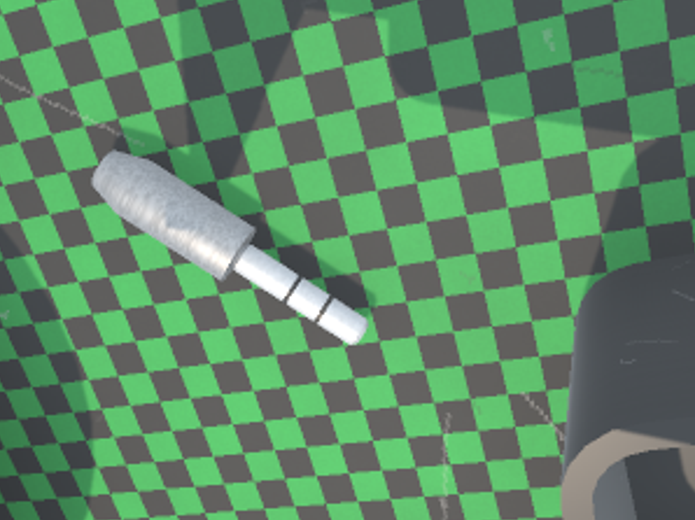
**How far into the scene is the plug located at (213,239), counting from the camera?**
approximately 0.182 meters

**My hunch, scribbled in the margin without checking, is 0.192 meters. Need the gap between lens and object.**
approximately 0.182 meters

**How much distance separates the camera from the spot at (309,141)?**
approximately 0.182 meters

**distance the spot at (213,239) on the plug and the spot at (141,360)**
approximately 0.047 meters

